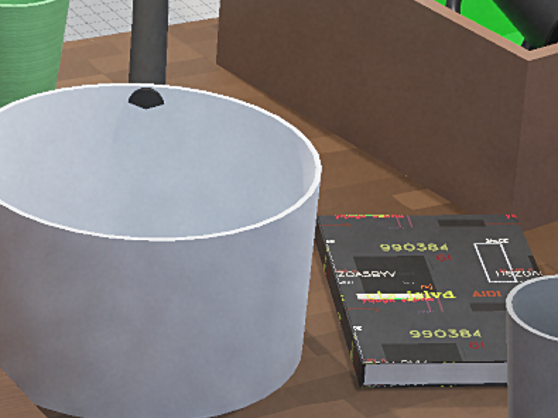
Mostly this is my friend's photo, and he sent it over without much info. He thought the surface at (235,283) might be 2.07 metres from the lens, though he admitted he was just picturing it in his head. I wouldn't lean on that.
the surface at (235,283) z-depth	1.75 metres
